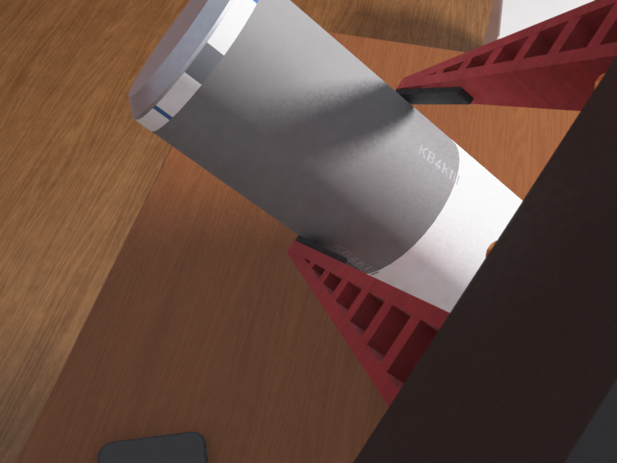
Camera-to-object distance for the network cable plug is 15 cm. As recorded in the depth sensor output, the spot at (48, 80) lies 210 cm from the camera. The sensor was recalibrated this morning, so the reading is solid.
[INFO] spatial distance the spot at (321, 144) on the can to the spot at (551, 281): 10.5 cm
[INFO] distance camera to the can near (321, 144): 19.8 cm
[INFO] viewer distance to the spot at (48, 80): 210 cm
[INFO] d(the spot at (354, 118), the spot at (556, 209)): 9.8 cm
